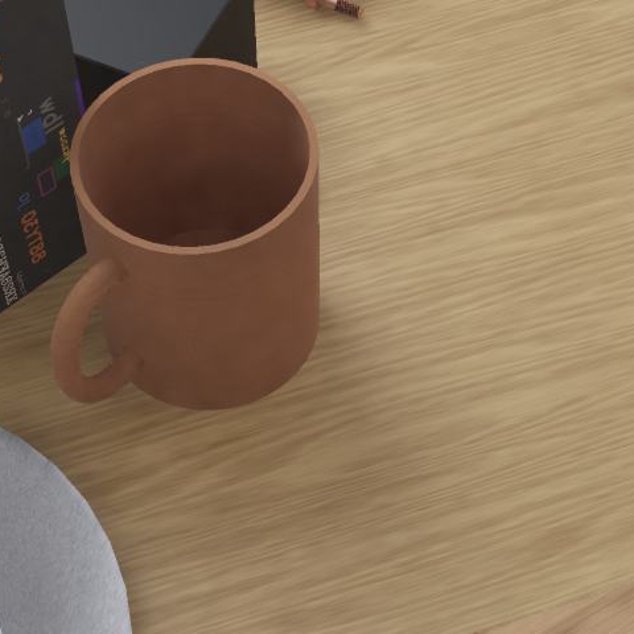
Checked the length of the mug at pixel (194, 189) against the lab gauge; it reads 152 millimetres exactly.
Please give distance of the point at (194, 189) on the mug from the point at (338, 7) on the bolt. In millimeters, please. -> 155
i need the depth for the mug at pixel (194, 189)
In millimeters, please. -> 747
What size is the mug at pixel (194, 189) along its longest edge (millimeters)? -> 152
